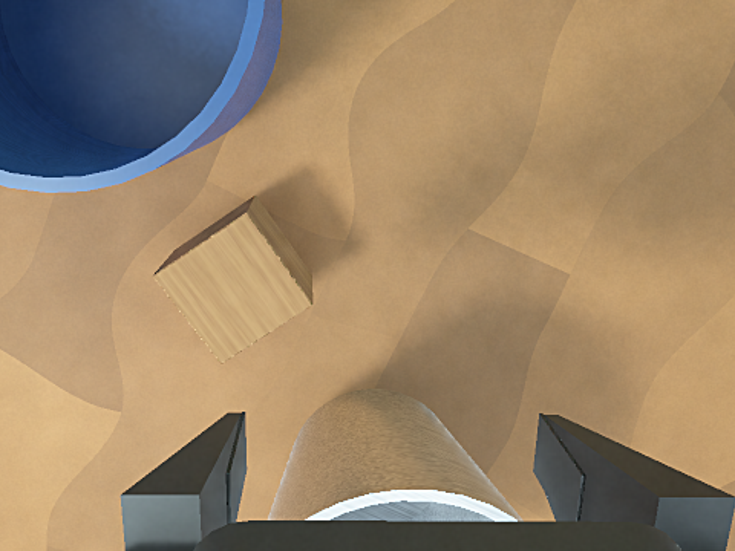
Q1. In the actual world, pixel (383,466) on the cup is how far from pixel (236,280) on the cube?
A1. 65 millimetres

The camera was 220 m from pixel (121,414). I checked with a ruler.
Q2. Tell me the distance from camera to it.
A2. It looks closer to 222 millimetres, so I'd double-check that 220 m.

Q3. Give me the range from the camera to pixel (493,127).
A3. 208 millimetres

